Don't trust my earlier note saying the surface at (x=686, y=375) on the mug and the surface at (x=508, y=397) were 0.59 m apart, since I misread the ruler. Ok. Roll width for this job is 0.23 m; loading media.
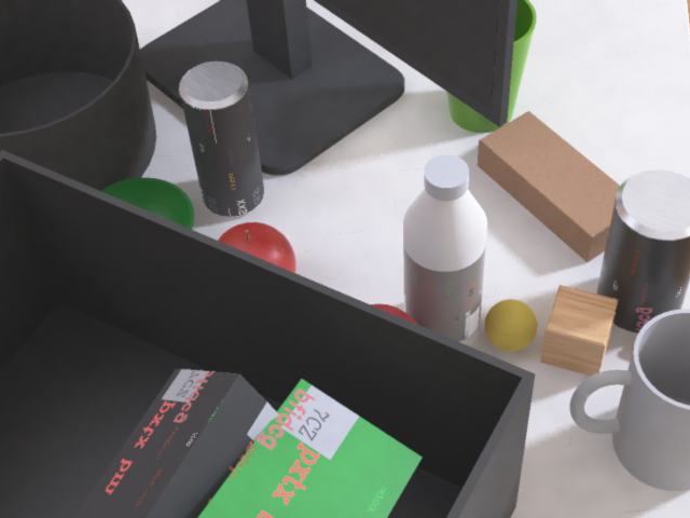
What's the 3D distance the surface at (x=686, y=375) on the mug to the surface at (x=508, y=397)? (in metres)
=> about 0.195 m
